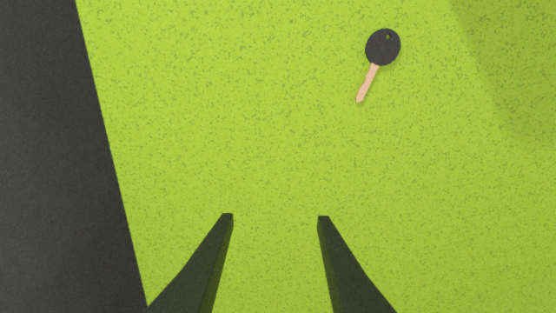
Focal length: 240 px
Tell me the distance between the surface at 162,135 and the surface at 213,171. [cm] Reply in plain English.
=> Estimated: 5cm.
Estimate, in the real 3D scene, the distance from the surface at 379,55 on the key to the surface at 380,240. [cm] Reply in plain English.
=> Roughly 18cm.
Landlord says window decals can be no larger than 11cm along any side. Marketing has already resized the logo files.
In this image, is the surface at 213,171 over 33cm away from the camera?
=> No.
